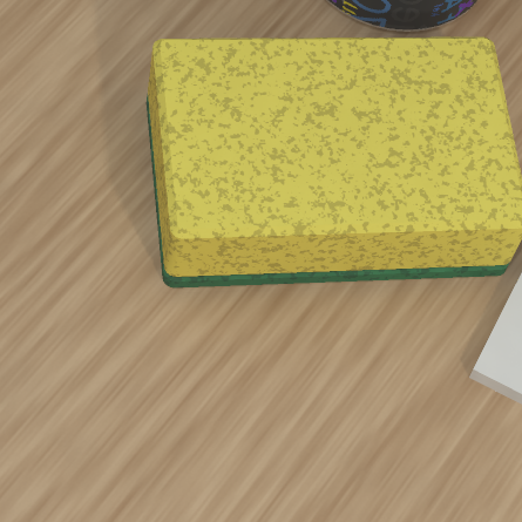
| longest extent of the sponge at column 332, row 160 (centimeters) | 11 |
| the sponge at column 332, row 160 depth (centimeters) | 51.3 |
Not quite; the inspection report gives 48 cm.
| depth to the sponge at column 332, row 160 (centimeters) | 48 |
